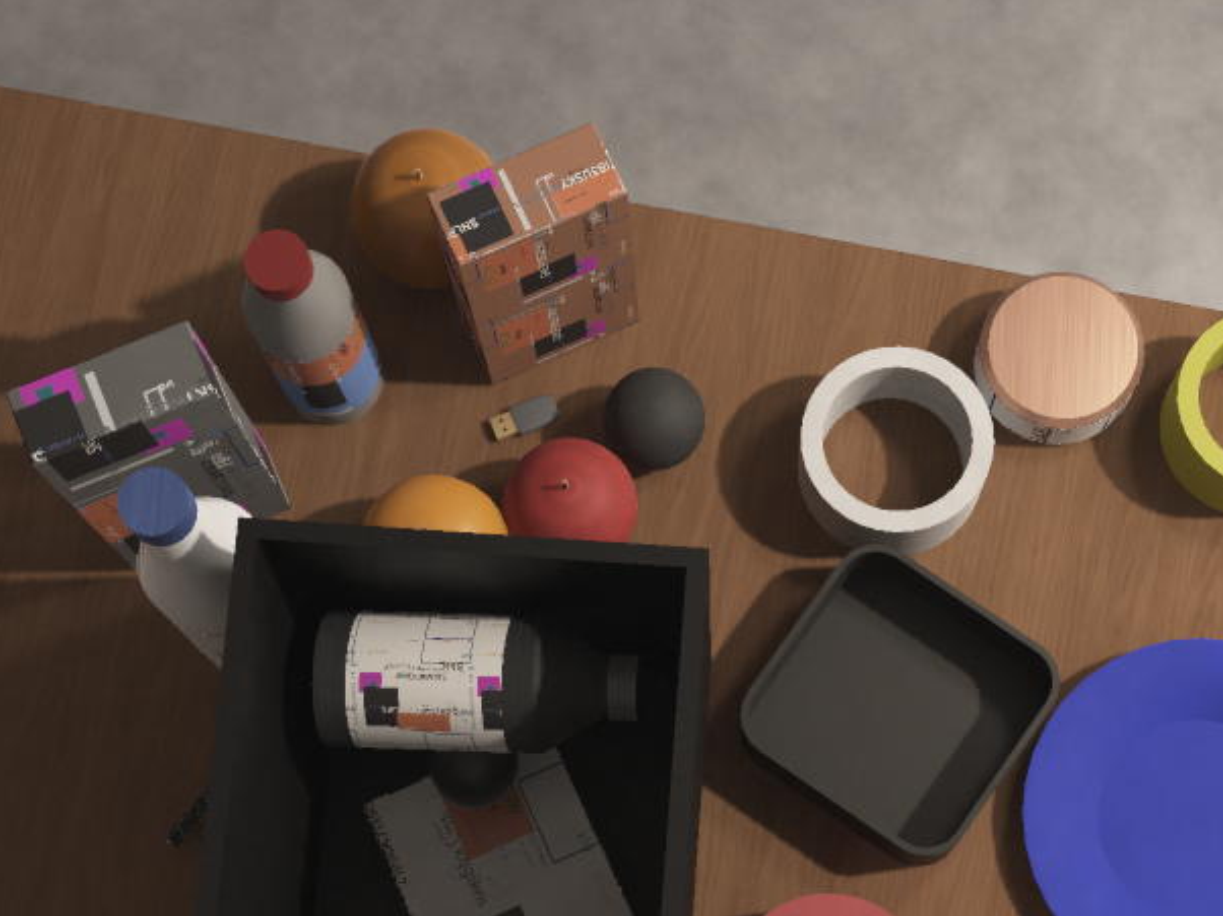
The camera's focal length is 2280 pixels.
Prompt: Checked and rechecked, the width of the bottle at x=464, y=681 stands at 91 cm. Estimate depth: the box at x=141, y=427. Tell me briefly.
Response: Looks like 102 cm.

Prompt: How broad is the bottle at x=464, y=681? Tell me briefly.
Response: It looks closer to 6 cm, so I'd double-check that 91 cm.

